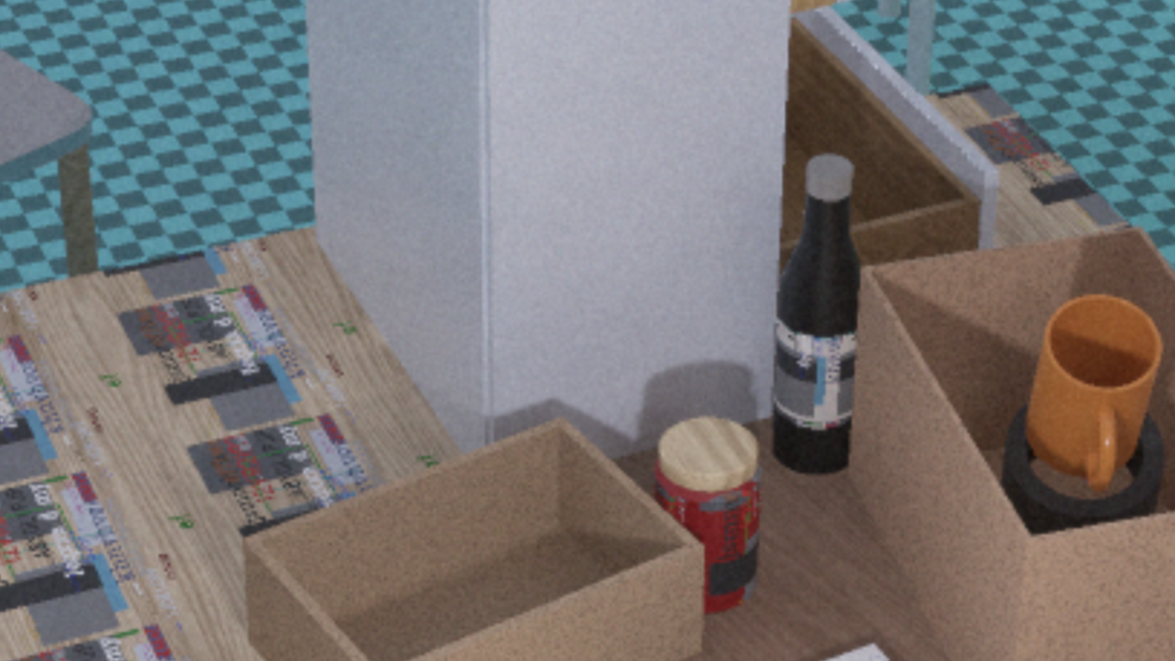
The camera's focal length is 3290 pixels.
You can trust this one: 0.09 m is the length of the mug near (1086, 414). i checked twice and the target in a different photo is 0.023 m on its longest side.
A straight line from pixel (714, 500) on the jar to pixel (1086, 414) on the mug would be 0.19 m long.
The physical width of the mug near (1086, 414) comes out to 0.05 m.
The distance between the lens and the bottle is 1.71 m.
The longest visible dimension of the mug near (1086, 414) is 0.09 m.
